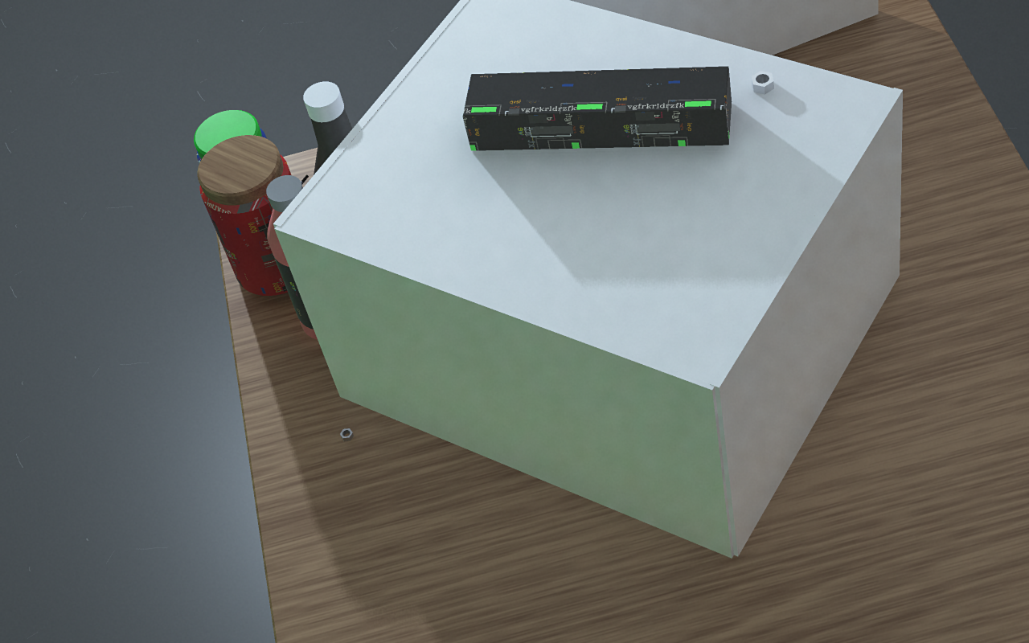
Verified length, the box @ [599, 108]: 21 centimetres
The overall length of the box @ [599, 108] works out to 21 centimetres.
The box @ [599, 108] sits 136 centimetres from the camera.
